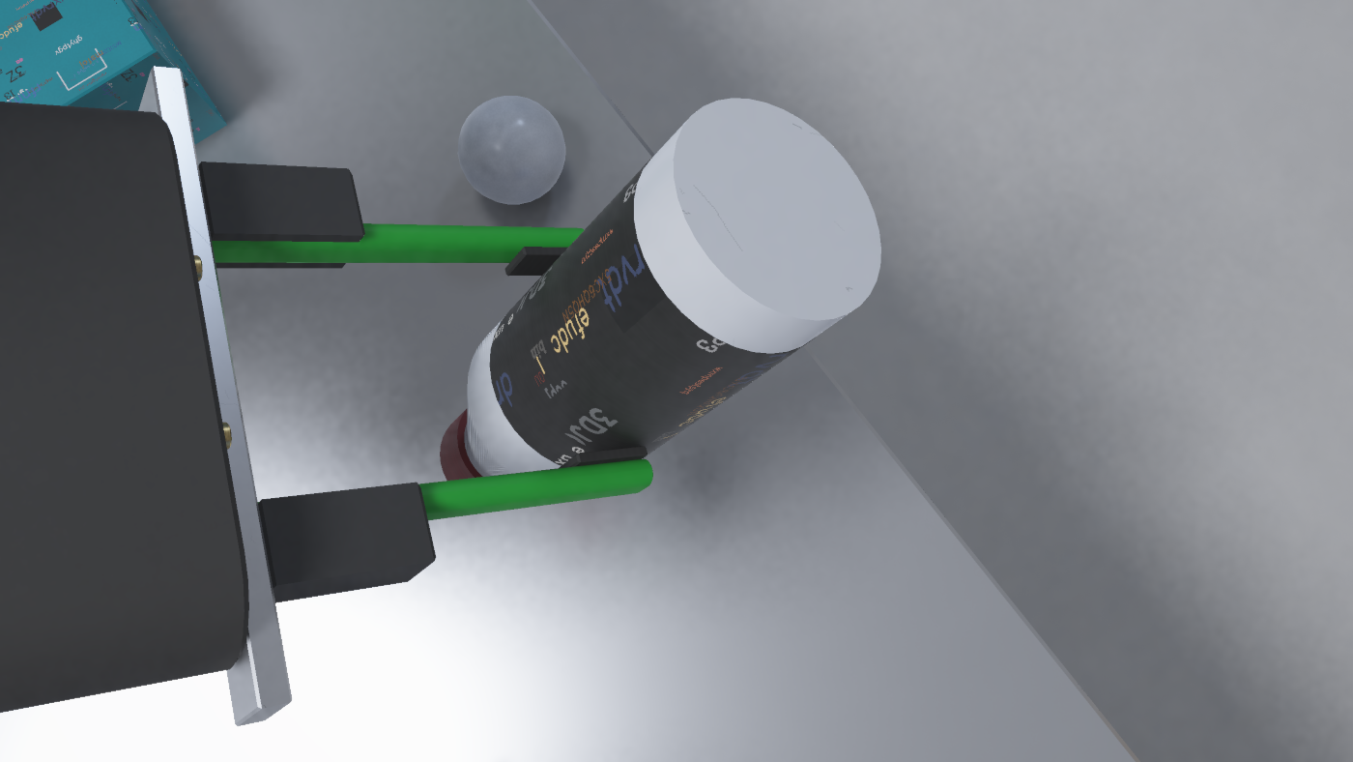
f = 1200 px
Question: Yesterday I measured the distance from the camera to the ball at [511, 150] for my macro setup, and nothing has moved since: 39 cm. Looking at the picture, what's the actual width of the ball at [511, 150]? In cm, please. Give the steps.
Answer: Depth = 39.0 cm (from the question)
Edges: (458, 149), (564, 149)
Size in the image = 564 - 458 = 106 px
Real size = depth * size in the image / focal length = 39.0 * 106 / 1200 = 3.4 cm
